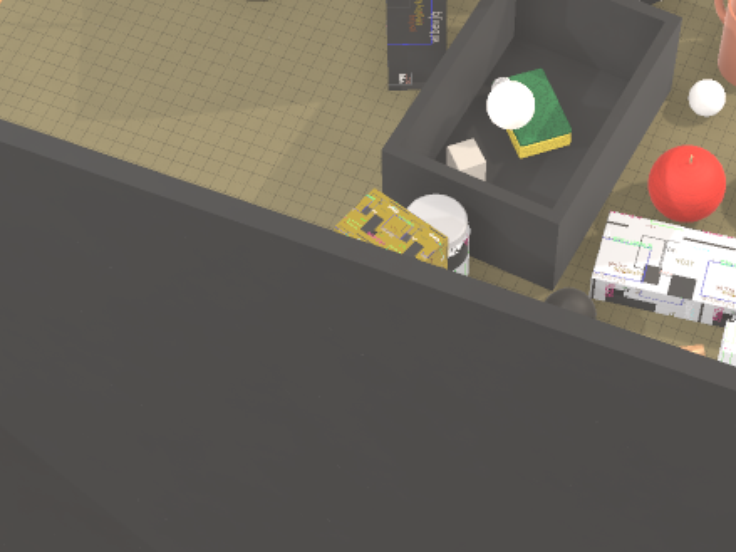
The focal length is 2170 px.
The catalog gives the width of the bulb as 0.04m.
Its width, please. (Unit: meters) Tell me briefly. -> 0.04m, going by the figure you gave.
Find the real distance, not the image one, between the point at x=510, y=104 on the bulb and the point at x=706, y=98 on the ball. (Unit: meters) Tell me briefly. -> 0.18m
